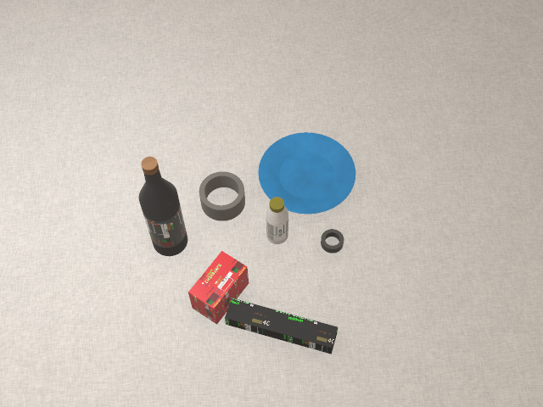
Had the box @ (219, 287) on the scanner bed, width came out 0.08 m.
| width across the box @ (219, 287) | 0.08 m |
